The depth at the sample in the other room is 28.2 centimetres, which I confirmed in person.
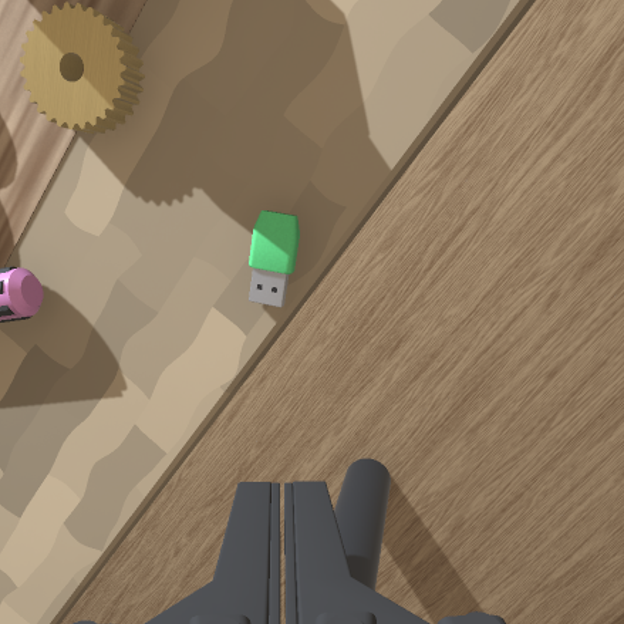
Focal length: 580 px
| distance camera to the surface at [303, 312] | 111.1 centimetres |
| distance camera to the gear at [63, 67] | 19.6 centimetres |
